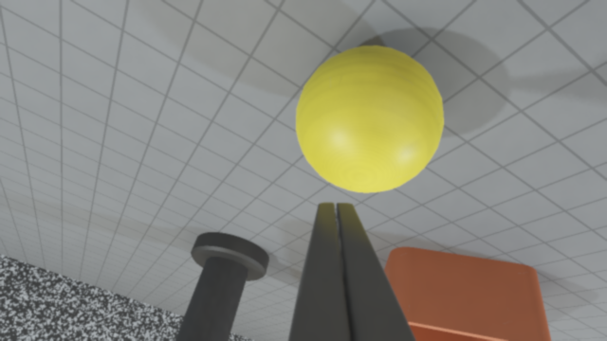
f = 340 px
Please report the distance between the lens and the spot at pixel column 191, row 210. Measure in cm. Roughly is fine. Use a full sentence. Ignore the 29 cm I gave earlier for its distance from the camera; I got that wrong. Seen from the camera, the spot at pixel column 191, row 210 lies at a depth of 35 cm.
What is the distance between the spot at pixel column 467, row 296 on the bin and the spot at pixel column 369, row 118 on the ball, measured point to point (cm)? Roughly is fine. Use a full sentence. The 3D distance between the spot at pixel column 467, row 296 on the bin and the spot at pixel column 369, row 118 on the ball comes to 23 cm.
